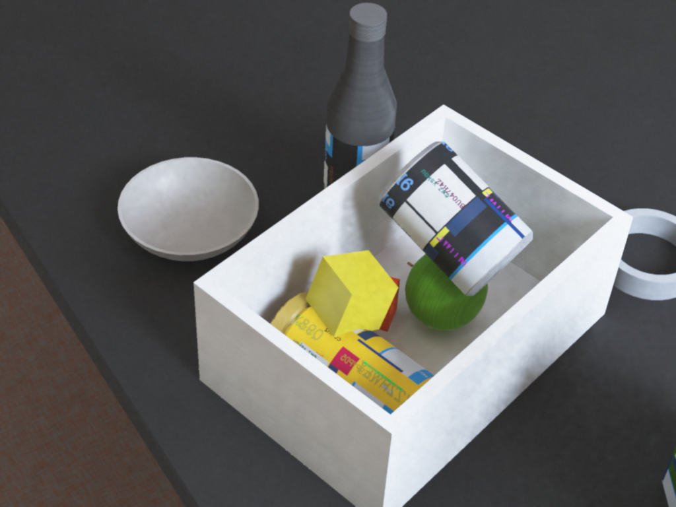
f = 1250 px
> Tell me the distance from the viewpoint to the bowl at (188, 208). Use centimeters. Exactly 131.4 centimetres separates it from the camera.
131.4 centimetres
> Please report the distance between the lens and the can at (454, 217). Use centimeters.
Roughly 109.4 centimetres
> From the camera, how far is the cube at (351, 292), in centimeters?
Roughly 107.5 centimetres
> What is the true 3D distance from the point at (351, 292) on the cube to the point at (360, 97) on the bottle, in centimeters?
Roughly 20.6 centimetres
